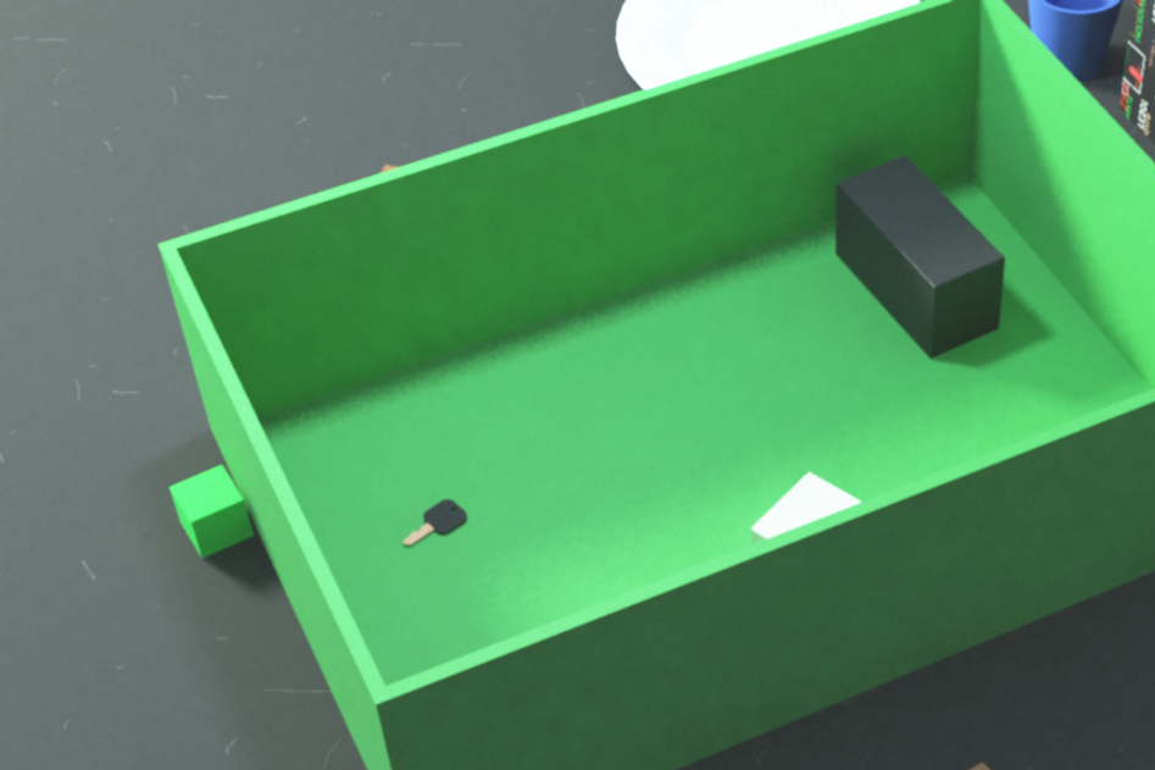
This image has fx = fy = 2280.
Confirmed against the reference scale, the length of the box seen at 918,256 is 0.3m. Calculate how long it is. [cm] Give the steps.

Real size ≈ 30.0 cm (from the question)
Answer: 30.0 cm
